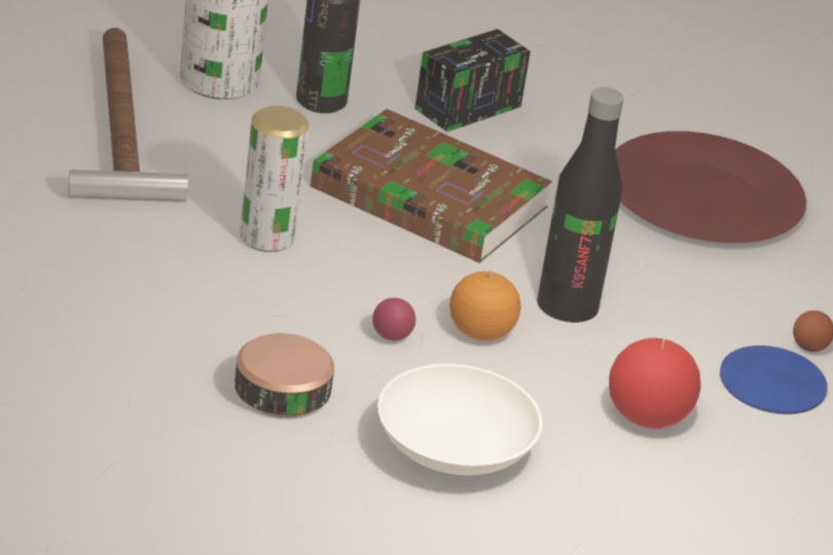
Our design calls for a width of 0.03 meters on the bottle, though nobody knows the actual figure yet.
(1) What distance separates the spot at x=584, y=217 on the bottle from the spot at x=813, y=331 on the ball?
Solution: 0.25 meters
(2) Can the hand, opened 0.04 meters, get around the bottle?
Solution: no
